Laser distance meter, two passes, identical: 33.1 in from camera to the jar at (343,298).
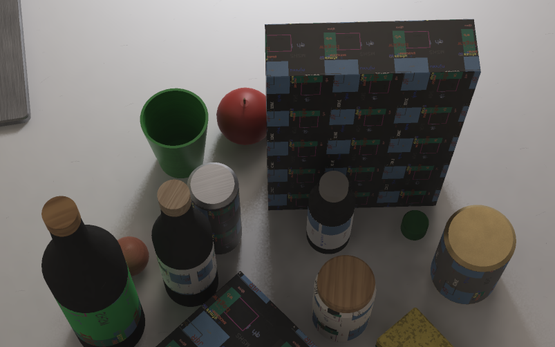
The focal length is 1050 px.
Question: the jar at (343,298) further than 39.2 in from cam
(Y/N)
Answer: N.

